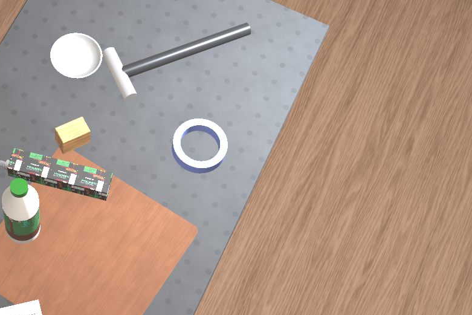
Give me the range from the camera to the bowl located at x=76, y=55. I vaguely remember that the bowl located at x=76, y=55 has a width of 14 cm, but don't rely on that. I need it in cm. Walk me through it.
Real size ≈ 10.0 cm
Opposite edges: (50, 55), (101, 55)
Size in pixels = 101 - 50 = 51 px
Focal length ≈ 980 px
Depth = focal length · real size / size in pixels = 980 · 10.0 / 51 = 192.2 cm
